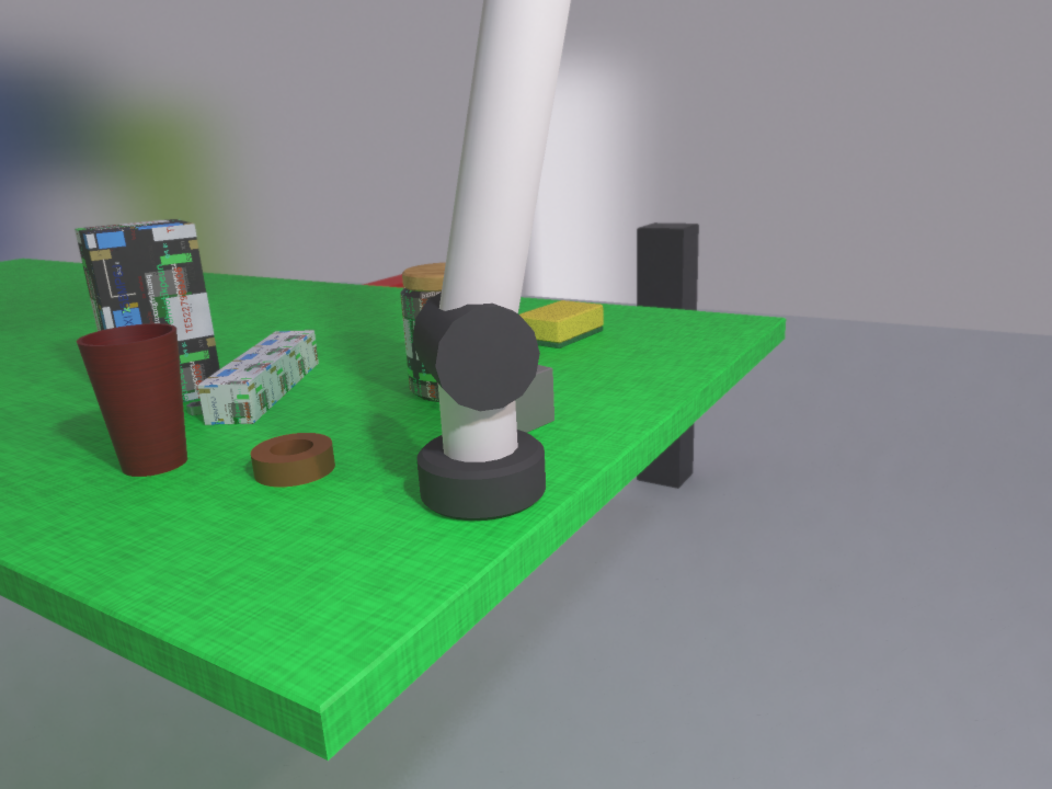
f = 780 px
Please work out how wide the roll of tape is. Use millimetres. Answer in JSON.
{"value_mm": 58}
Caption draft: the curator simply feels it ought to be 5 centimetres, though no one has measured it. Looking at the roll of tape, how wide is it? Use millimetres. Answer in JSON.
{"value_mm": 58}
